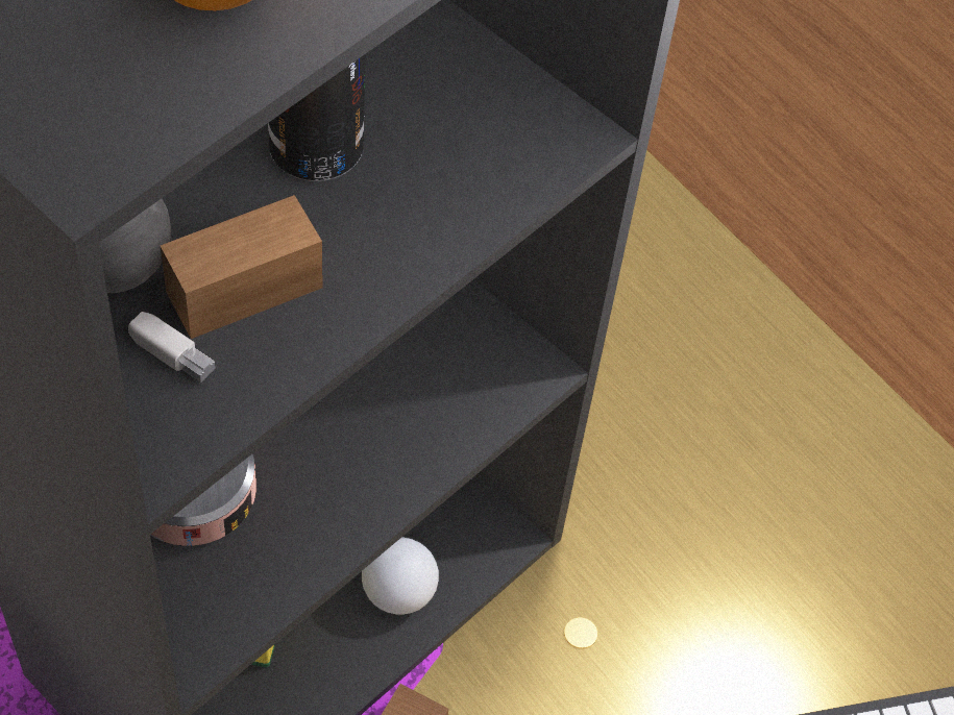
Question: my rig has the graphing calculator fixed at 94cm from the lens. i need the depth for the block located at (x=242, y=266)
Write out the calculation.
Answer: Physical span ≈ 8.4 cm
Edges: (168, 294), (319, 236)
Span in pixels = √((319 − 168)² + (294 − 236)²) = 162 px
Focal length ≈ 1850 px
Depth = focal length × physical span ÷ span in pixels = 1850 × 8.4 ÷ 162 = 95.9 cm
